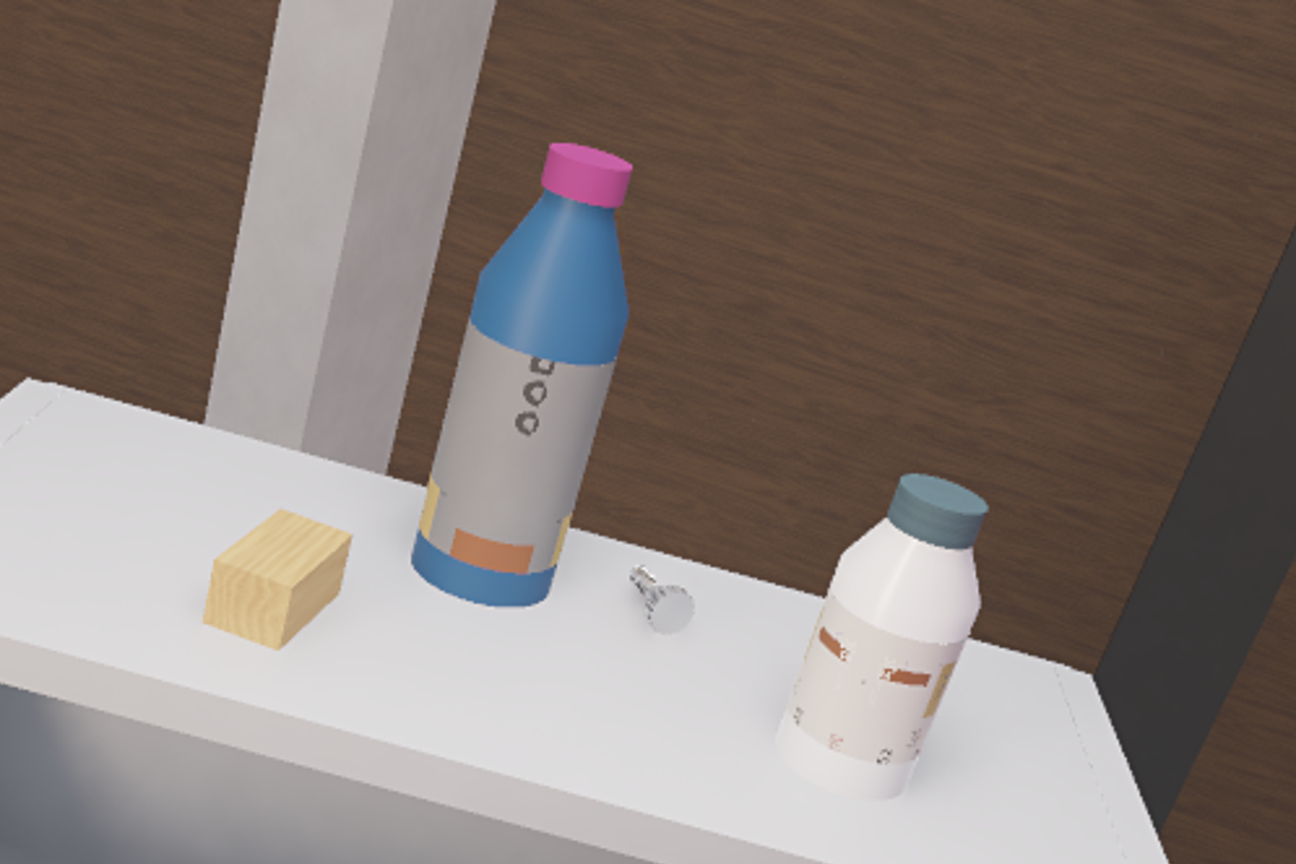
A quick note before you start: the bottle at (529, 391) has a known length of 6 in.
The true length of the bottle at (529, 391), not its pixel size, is 6 in.
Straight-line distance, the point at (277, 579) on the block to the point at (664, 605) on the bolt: 6 in.
